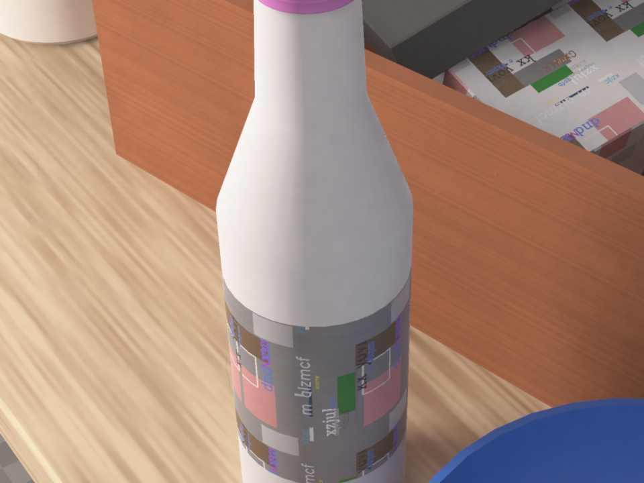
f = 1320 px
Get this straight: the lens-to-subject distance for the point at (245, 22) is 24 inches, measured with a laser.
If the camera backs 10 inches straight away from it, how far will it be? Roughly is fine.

34 inches

